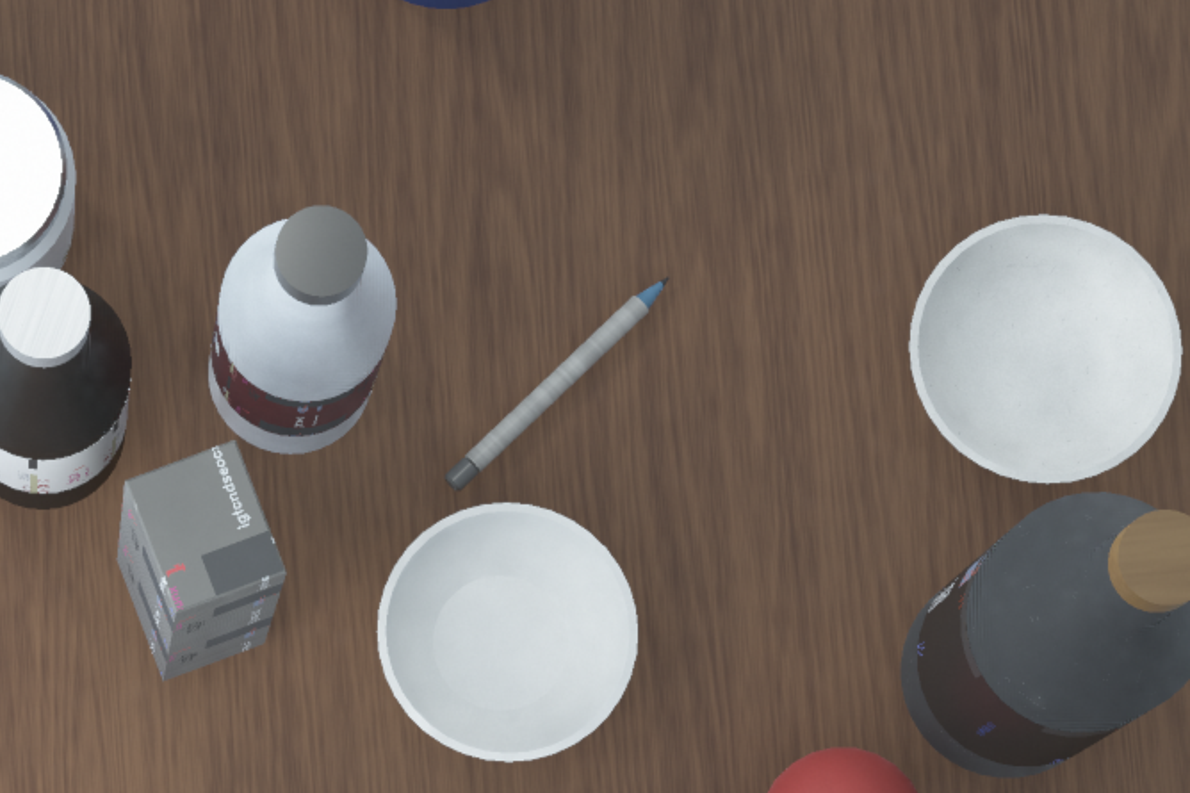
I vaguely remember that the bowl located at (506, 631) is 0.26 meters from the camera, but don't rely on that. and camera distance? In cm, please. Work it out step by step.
Real span: about 9.2 cm
Opposite edges: (378, 631), (636, 631)
Apparent span = 636 - 378 = 258 px
Focal length: about 5810 px
Distance from the camera = focal length * real span / apparent span = 5810 * 9.2 / 258 = 207.2 cm
